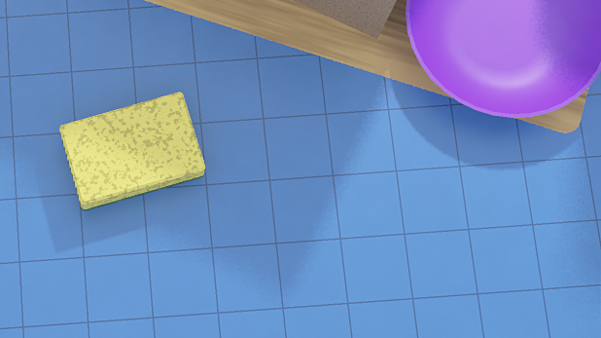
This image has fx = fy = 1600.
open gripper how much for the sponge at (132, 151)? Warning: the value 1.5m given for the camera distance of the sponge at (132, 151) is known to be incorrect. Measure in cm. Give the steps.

Depth ≈ 127.6 cm
Opposite edges: (120, 108), (145, 193)
Span in pixels = √((145 - 120)² + (193 - 108)²) = 89 px
Physical span = depth × span in pixels / focal length = 127.6 × 89 / 1600 = 7.1 cm
